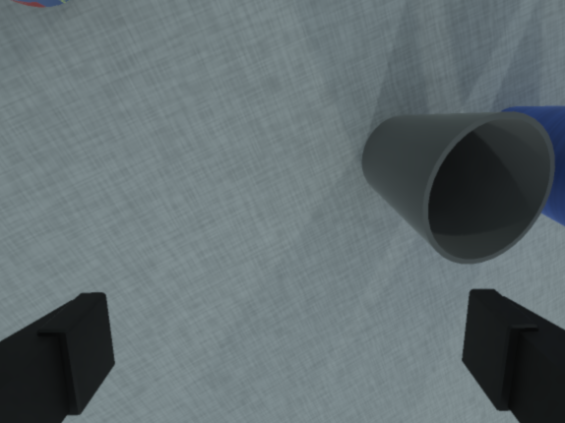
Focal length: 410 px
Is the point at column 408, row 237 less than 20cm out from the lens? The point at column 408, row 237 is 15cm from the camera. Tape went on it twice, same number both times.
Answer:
yes
